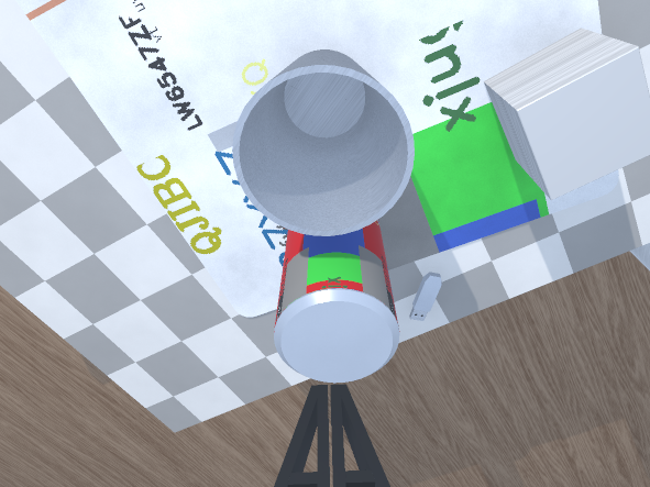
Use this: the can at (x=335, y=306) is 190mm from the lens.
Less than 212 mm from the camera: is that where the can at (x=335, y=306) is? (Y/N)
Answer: Y.
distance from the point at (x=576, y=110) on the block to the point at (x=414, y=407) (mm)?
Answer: 1085 mm.
